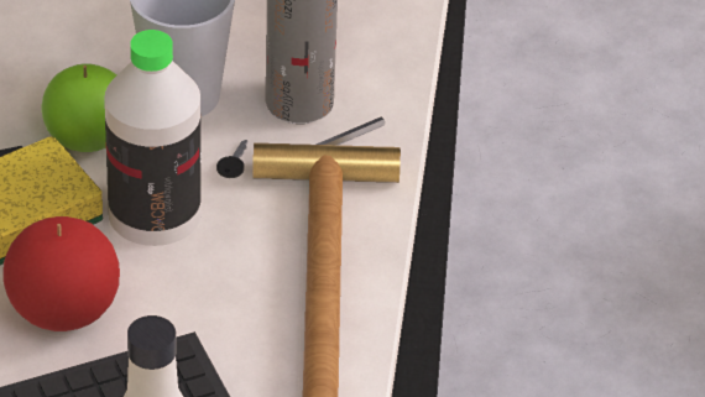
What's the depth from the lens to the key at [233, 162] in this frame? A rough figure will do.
2.3 metres
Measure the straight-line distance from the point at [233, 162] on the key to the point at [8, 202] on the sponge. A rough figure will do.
0.2 metres
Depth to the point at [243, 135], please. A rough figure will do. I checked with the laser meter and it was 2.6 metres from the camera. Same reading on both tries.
2.6 metres
